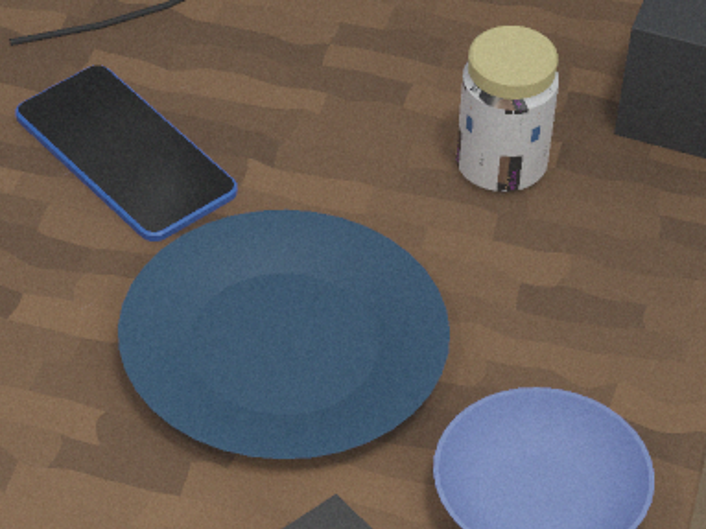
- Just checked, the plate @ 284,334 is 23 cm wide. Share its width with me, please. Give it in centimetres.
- 23 cm, as you mentioned.
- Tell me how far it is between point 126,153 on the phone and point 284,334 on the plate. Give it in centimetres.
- Straight line: 21 cm.
